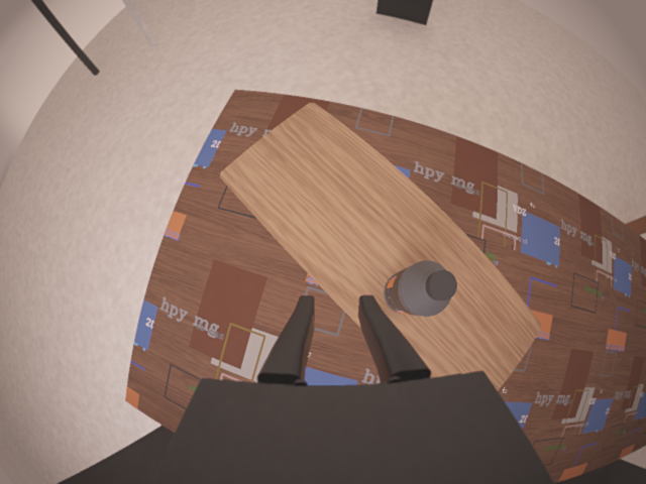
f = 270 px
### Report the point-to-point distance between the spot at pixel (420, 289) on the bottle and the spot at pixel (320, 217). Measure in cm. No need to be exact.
21 cm

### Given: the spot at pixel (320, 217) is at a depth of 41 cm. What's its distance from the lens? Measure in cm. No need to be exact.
41 cm

